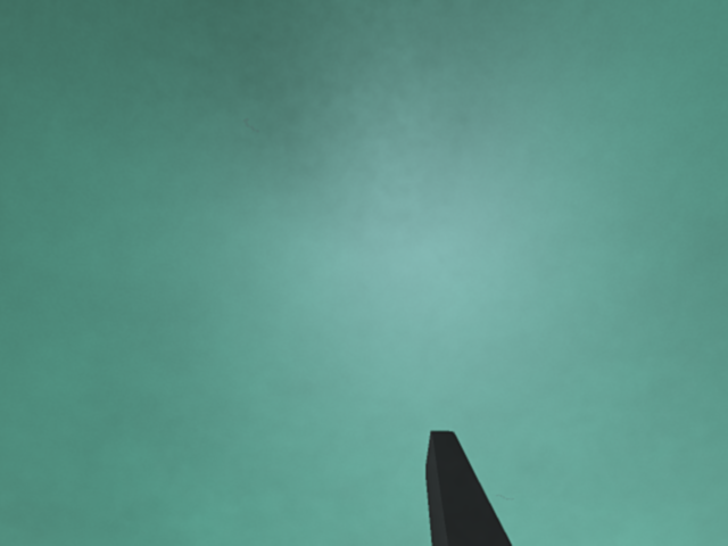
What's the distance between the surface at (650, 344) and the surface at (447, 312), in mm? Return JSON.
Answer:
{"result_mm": 72}
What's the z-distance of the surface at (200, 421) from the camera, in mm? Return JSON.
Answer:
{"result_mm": 229}
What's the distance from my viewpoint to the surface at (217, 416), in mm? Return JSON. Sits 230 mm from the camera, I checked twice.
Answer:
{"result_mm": 230}
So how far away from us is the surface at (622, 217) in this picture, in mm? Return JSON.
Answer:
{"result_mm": 189}
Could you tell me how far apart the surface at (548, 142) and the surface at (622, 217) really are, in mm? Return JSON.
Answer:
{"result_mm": 35}
